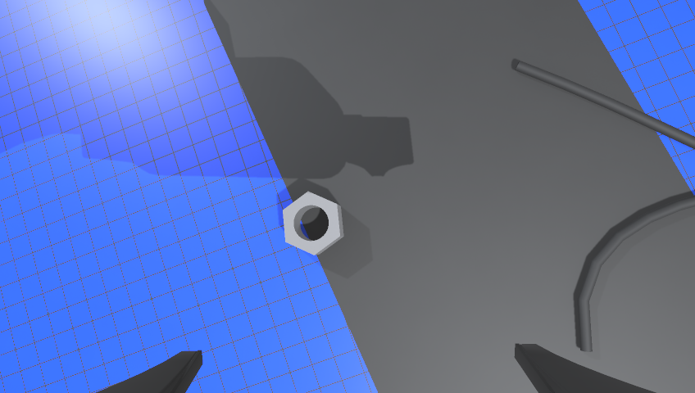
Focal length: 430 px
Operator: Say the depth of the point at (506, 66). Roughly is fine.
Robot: 26 centimetres
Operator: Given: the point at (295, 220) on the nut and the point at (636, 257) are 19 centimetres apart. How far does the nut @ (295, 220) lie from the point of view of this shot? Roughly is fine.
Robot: 25 centimetres
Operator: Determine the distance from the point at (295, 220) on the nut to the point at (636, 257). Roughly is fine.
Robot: 19 centimetres
